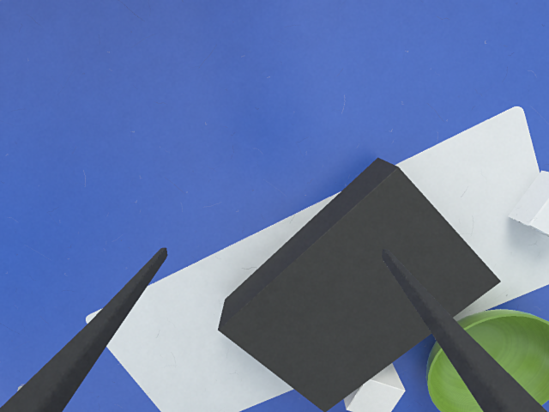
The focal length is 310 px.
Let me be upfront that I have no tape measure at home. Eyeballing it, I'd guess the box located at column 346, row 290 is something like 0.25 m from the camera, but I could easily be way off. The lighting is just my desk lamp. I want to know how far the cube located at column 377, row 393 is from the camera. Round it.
0.36 m
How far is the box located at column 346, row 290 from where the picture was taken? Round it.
0.31 m
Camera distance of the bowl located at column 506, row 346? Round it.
0.4 m
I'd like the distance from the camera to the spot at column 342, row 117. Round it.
0.32 m
